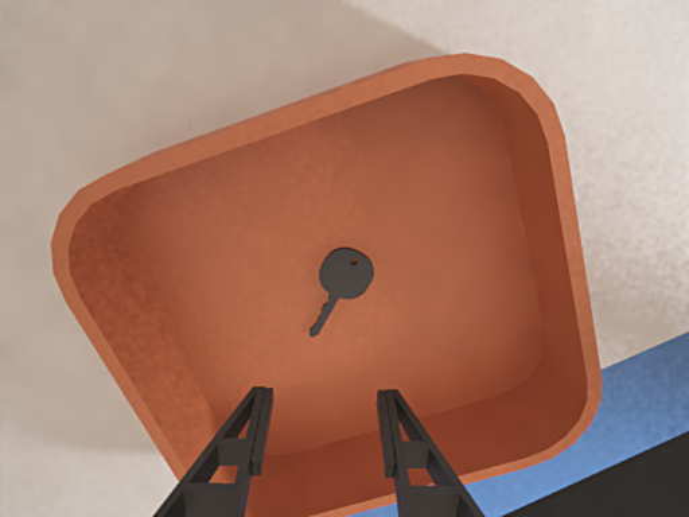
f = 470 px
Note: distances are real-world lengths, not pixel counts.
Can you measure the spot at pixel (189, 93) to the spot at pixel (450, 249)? The 3D distance between the spot at pixel (189, 93) and the spot at pixel (450, 249) comes to 14.7 centimetres.
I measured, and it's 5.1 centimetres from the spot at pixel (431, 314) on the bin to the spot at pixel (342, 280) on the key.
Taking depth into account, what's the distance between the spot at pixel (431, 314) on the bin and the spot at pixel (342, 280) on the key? Measured point to point, the spot at pixel (431, 314) on the bin and the spot at pixel (342, 280) on the key are 5.1 centimetres apart.
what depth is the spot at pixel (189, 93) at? The depth at the spot at pixel (189, 93) is 20.5 centimetres.
